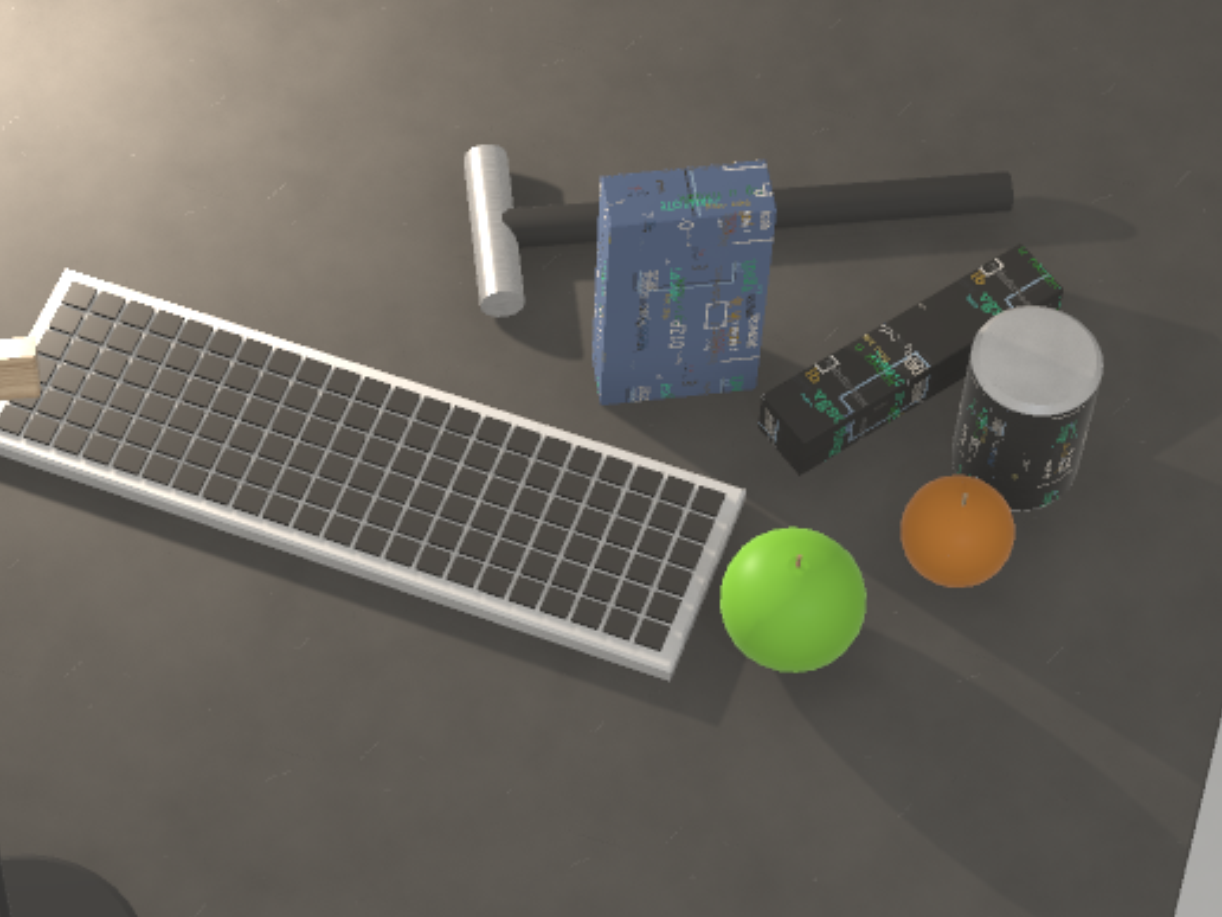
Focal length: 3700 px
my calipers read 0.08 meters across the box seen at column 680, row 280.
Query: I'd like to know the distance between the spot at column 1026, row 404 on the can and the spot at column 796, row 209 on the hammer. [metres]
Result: It comes to 0.2 meters.
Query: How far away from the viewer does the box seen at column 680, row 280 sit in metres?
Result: It's 1.68 meters away.
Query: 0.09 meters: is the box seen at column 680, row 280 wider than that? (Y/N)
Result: N
